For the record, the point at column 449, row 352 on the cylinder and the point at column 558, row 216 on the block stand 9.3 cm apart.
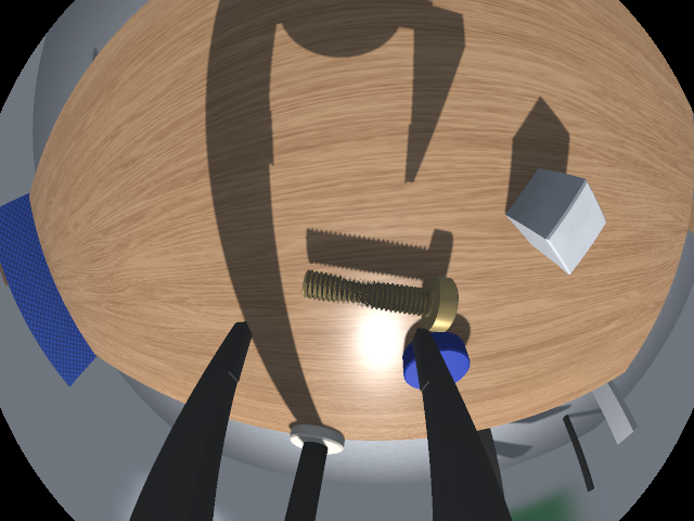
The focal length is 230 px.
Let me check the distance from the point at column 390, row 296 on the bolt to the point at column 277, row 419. It comes to 22.6 cm.
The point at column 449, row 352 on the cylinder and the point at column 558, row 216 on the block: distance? No need to estimate: it's 9.3 cm.
